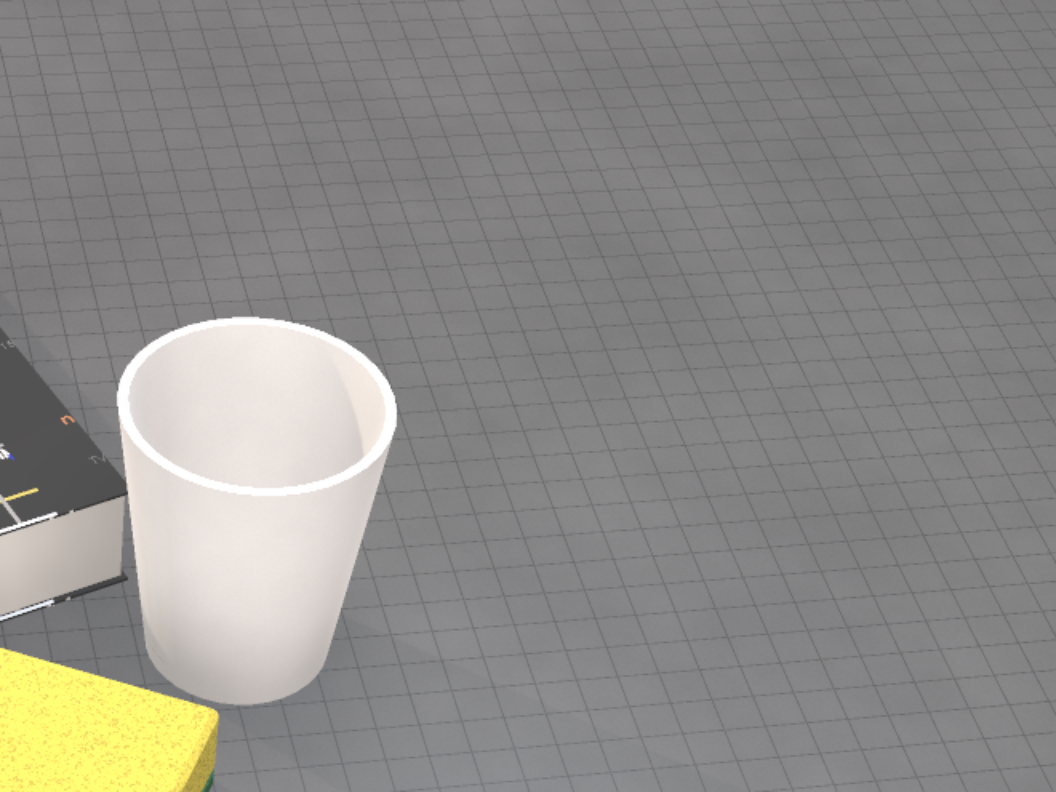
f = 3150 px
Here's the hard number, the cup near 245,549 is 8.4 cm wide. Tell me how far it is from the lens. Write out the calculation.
True span ≈ 8.4 cm (given)
Opposite edges: (132, 523), (374, 496)
Apparent span = √((374 - 132)² + (523 - 496)²) = 244 px
Depth = focal length × true span / apparent span = 3150 × 8.4 / 244 = 108.4 cm
